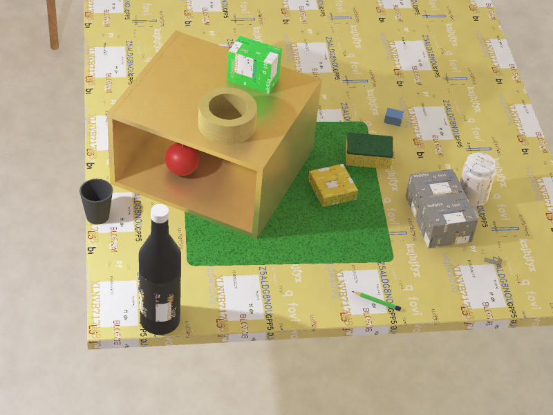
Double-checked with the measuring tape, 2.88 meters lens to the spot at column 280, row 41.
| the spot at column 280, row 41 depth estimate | 2.88 meters |
